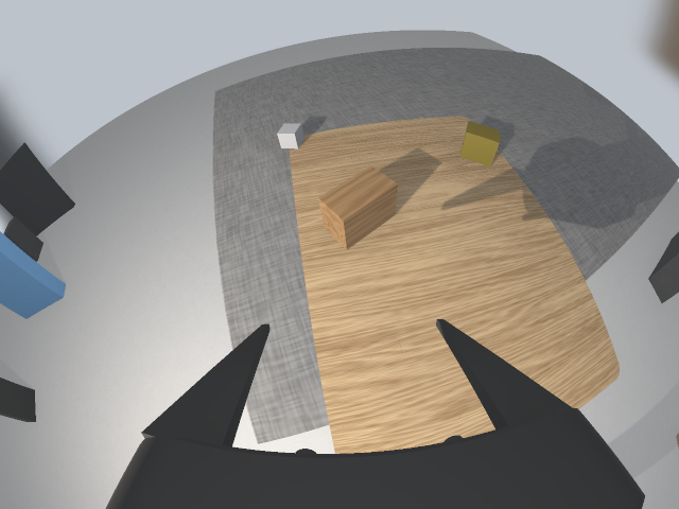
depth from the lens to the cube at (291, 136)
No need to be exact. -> The depth is 33 cm.
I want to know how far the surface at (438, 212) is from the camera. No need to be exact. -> Roughly 27 cm.
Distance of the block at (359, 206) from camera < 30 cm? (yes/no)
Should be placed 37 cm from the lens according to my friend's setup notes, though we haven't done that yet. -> yes
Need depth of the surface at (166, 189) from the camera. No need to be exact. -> 168 cm from the camera.
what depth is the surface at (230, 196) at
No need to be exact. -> Looks like 31 cm.
